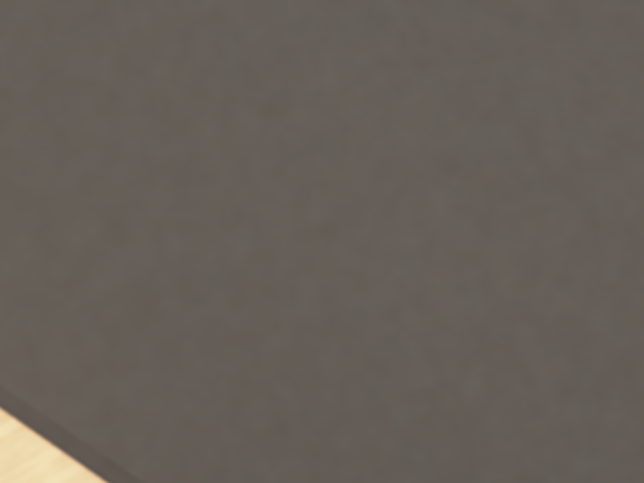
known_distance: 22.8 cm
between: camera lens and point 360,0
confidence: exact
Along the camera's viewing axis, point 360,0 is 22.8 cm out.
